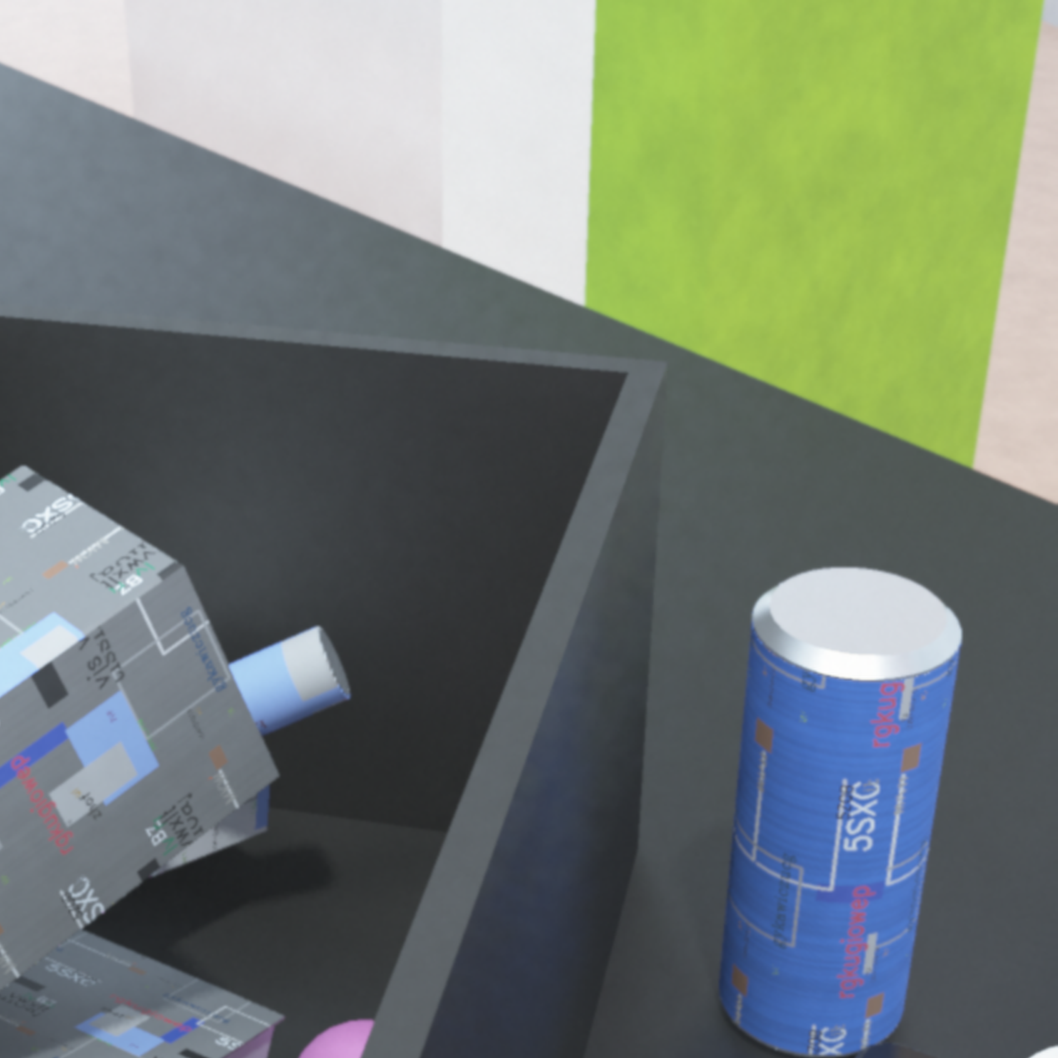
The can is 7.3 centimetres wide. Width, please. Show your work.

Real size ≈ 7.3 cm (your figure)
Answer: 7.3 cm
